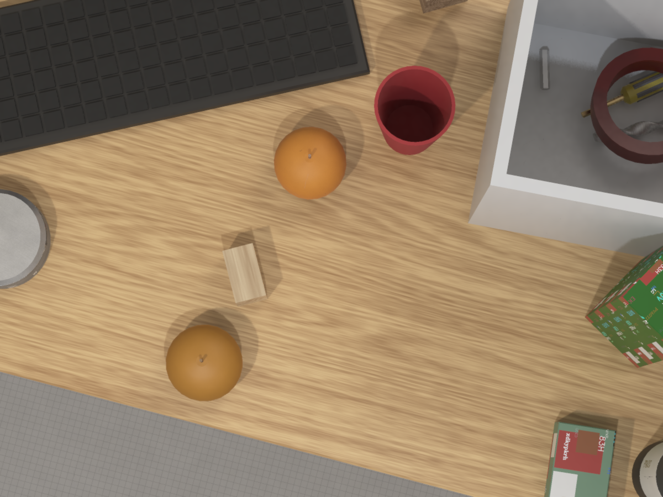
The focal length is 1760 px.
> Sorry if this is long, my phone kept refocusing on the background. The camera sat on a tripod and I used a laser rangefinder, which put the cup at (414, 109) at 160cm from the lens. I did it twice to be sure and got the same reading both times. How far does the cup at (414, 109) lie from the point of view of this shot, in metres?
1.6 metres.
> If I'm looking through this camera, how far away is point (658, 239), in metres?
The camera is 1.48 metres from point (658, 239).
